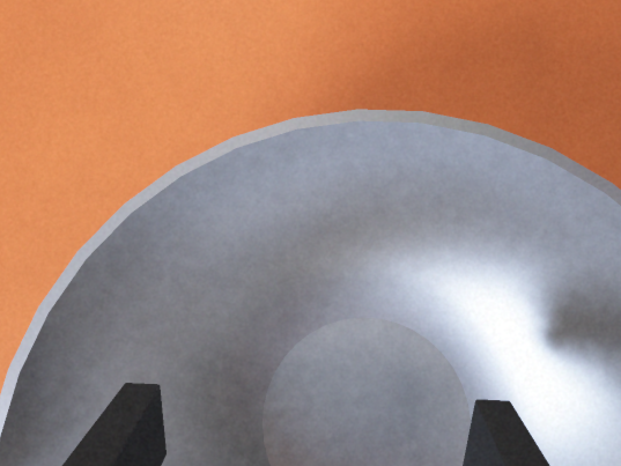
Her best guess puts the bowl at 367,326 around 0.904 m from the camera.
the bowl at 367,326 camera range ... 0.156 m
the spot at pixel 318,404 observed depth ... 0.154 m
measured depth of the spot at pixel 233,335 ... 0.153 m
